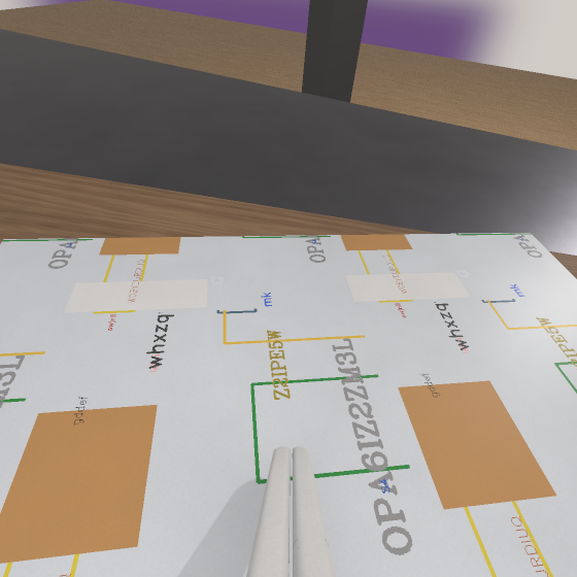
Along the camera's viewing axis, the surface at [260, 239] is 8.1 inches out.
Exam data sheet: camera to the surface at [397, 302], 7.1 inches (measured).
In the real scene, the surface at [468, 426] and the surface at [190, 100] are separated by 14.4 inches, point to point.
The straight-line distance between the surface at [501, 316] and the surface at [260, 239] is 5 inches.
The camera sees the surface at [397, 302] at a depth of 7.1 inches.
